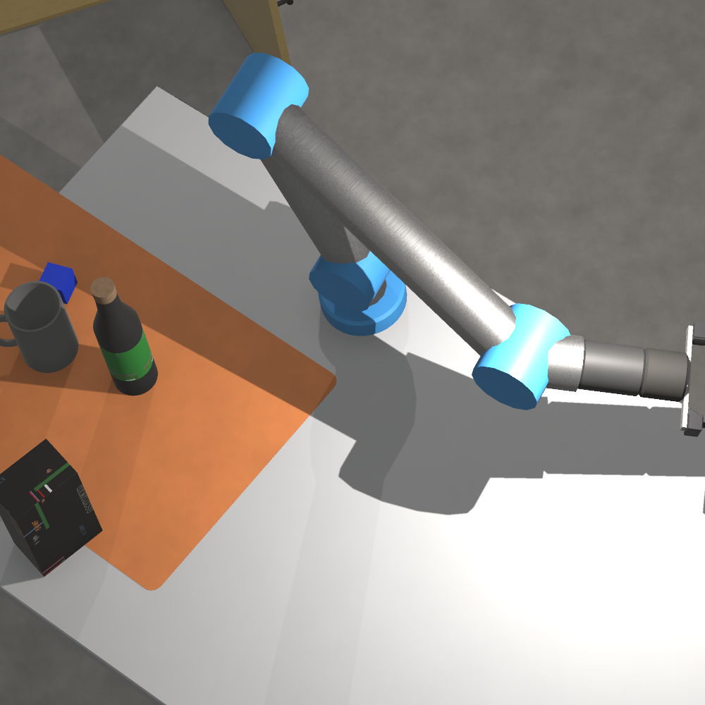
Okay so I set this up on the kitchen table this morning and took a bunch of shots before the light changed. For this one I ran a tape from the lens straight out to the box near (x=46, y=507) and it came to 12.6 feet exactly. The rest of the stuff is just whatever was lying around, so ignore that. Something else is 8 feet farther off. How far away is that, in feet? 20.6 feet.
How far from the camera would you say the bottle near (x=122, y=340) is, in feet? Approximately 13 feet.
